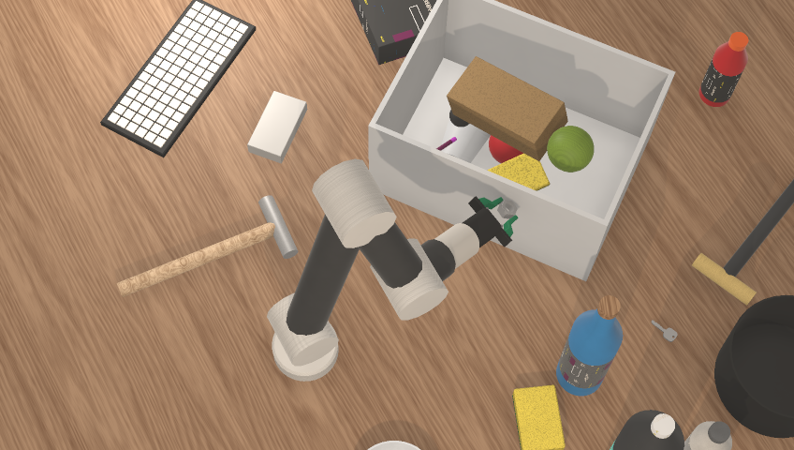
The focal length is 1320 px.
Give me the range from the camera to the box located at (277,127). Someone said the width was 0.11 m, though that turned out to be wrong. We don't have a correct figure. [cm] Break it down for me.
Actual size ~ 6.6 cm
Edge pixels: (260, 118), (294, 135)
Size in pixels = sqrt((294 - 260)**2 + (135 - 118)**2) = 38 px
Distance from the camera = focal length * actual size / size in pixels = 1320 * 6.6 / 38 = 229.3 cm
